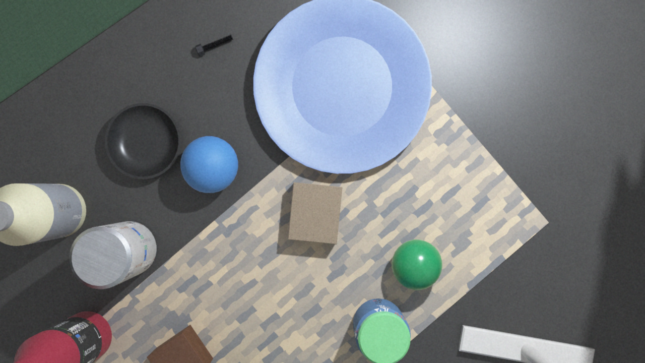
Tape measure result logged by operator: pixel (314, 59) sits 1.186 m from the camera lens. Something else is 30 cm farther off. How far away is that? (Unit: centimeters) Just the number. 148.6
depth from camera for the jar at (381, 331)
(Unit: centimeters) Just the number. 106.1
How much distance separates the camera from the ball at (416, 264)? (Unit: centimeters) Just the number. 111
